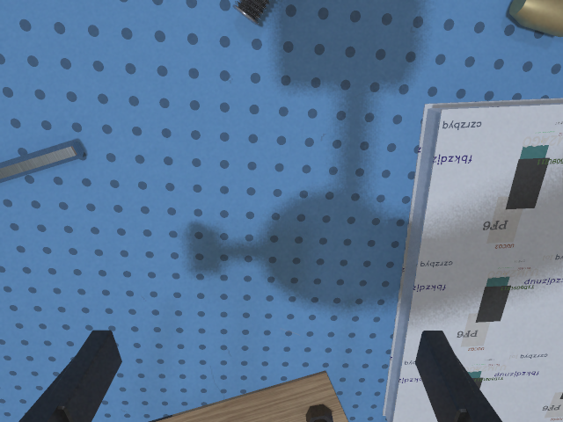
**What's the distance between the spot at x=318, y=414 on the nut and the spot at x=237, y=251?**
13.4 centimetres.

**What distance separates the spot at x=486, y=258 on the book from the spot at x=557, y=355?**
9.3 centimetres.

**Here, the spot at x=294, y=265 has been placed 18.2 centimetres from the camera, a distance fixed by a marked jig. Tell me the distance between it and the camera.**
18.2 centimetres.

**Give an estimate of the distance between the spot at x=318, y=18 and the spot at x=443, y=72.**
5.8 centimetres.

